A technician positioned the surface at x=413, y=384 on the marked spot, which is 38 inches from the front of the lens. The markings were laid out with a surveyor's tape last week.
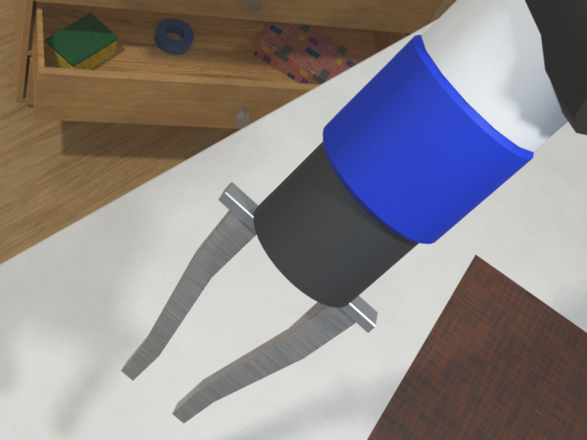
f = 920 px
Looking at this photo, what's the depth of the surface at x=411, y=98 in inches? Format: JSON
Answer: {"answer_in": 20.7}
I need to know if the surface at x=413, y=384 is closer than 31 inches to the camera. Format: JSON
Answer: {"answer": false}
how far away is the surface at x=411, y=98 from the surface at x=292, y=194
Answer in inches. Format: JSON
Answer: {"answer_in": 4}
